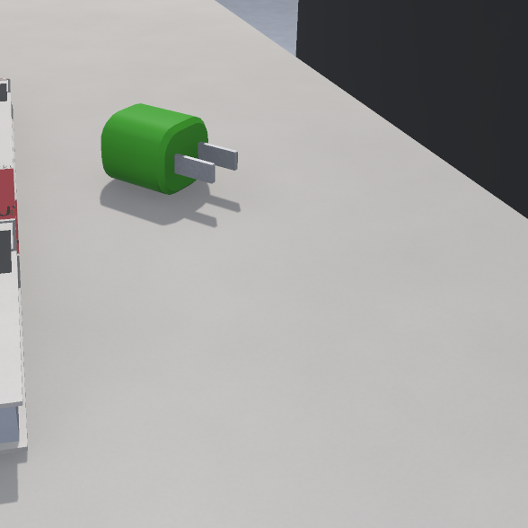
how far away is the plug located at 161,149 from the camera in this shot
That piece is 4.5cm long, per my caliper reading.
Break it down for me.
Actual size = 4.5 cm, as given
Endpoints: (102, 135), (236, 169)
Size in the image = sqrt((236 - 102)**2 + (169 - 135)**2) = 138 px
Focal length ~ 850 px
Depth = focal length * actual size / size in the image = 850 * 4.5 / 138 = 27.7 cm
